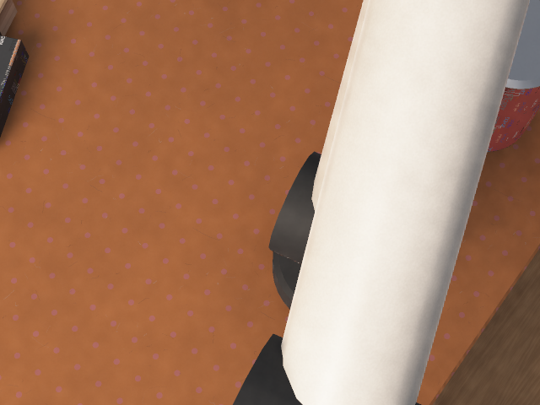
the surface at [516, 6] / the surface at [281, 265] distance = 36 centimeters
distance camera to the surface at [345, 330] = 31 centimeters
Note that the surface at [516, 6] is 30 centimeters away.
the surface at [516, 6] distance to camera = 30 centimeters
